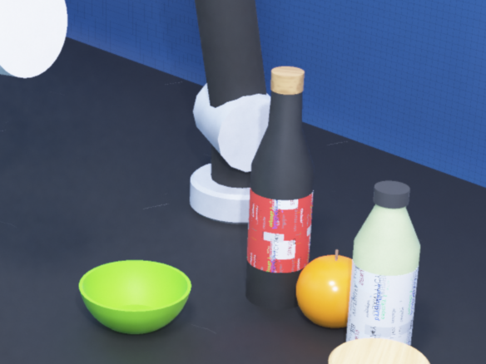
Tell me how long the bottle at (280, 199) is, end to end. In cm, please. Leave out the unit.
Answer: 24
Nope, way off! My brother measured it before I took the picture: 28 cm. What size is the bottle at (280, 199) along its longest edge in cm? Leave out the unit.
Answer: 28
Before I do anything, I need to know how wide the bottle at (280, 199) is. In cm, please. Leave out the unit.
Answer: 7
